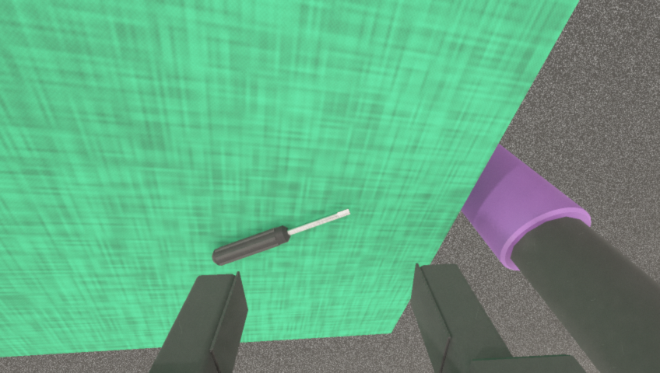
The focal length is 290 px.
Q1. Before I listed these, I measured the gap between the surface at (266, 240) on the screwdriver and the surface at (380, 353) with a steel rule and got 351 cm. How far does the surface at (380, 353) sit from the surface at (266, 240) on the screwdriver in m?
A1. 3.51 metres

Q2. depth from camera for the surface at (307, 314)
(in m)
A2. 0.466 metres

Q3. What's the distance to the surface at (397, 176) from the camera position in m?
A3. 0.324 metres

